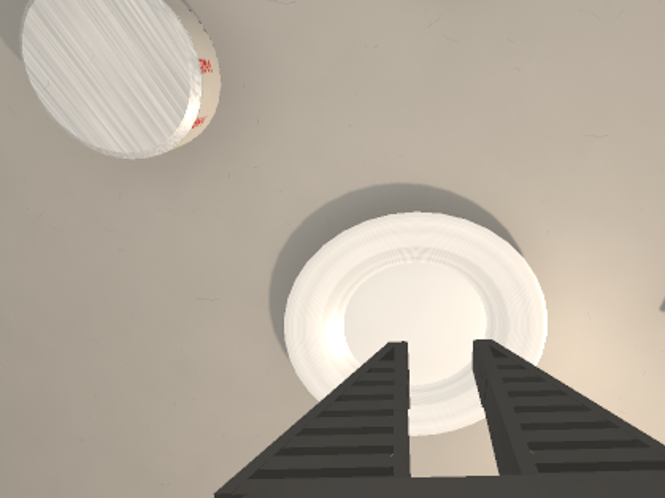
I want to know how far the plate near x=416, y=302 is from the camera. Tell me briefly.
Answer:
29.8 centimeters from the camera.
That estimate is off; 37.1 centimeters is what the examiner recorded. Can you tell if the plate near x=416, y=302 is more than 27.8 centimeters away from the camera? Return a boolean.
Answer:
True
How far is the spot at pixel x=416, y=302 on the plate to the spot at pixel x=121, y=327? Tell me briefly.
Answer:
It comes to 25.5 centimeters.
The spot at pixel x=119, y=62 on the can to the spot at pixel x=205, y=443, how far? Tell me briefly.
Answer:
I get 34.7 centimeters.
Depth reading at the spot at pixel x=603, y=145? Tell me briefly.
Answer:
The depth is 30.9 centimeters.
